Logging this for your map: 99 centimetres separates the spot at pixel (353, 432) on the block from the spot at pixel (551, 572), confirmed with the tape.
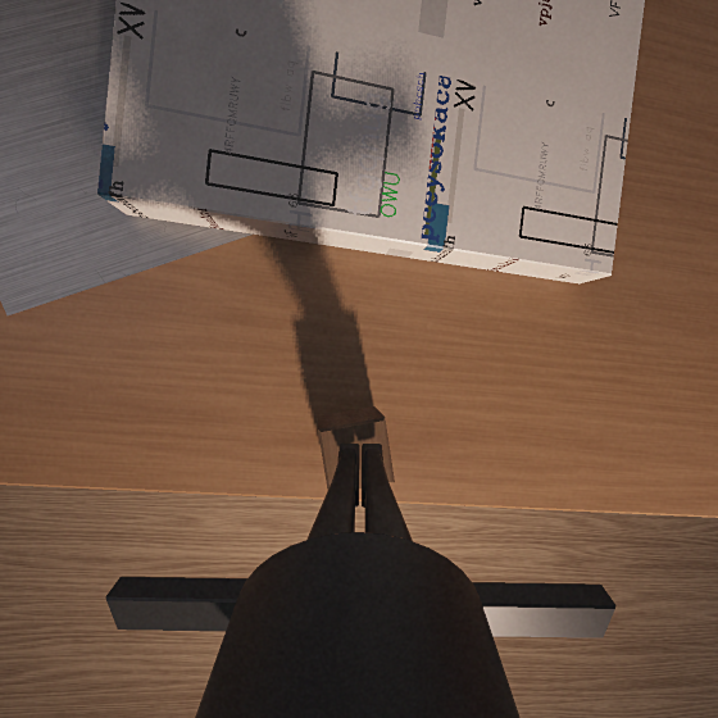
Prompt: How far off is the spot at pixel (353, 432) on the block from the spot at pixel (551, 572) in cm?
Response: 99 centimetres

